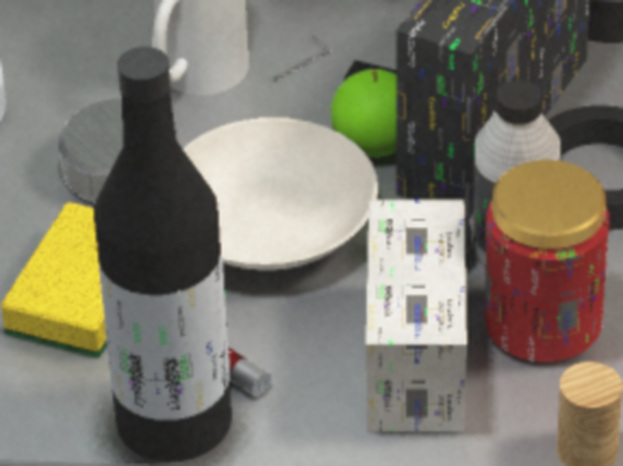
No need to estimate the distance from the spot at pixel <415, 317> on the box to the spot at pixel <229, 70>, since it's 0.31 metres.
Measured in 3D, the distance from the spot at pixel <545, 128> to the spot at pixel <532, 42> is 0.11 metres.
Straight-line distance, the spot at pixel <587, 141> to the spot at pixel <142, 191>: 0.4 metres.
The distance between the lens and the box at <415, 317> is 1.45 metres.
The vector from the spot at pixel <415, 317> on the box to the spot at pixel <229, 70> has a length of 0.31 metres.
